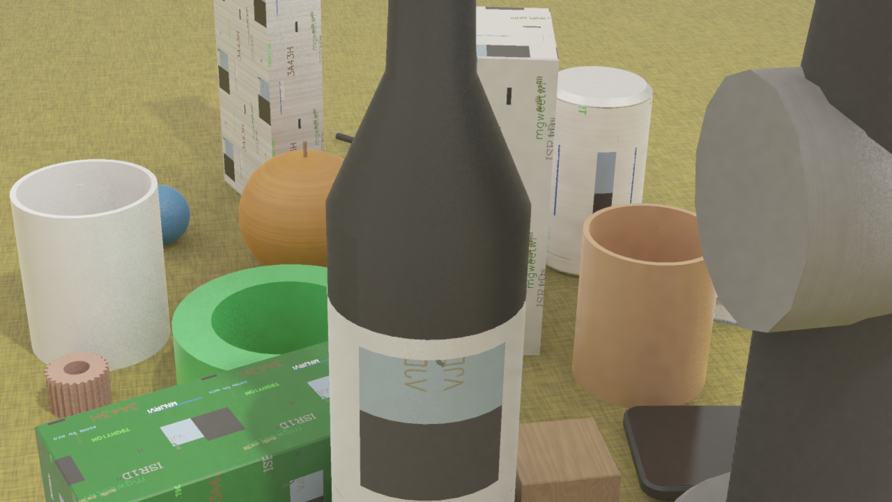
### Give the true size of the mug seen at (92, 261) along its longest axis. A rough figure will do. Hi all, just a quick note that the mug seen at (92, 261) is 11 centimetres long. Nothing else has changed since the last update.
11 centimetres

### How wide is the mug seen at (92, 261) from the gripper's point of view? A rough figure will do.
About 7 centimetres

